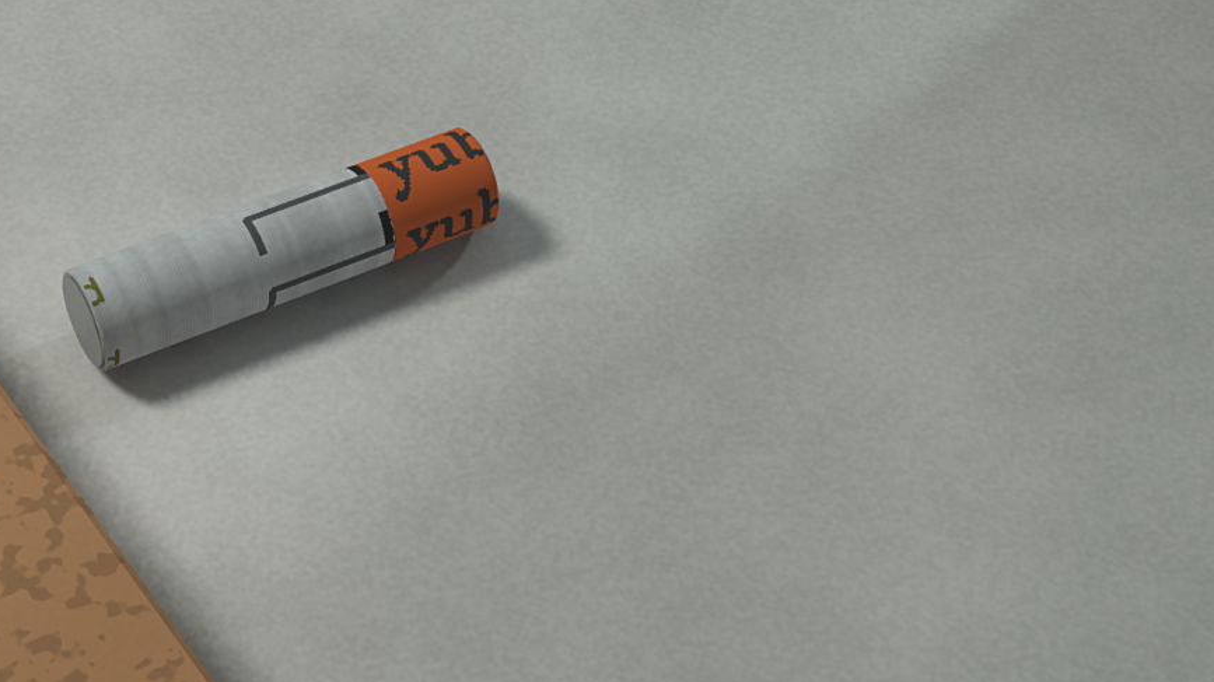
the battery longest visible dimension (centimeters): 4.5
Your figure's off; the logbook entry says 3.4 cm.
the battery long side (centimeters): 3.4
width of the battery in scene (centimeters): 0.8
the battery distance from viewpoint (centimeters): 19.5
